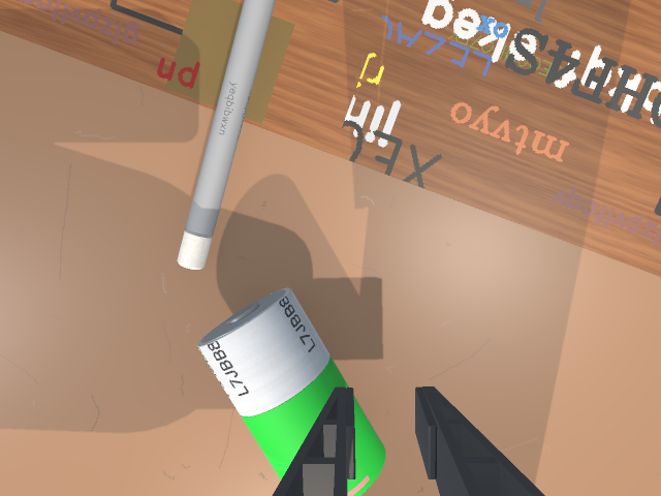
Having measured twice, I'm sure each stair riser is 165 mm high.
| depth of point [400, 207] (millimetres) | 154 |
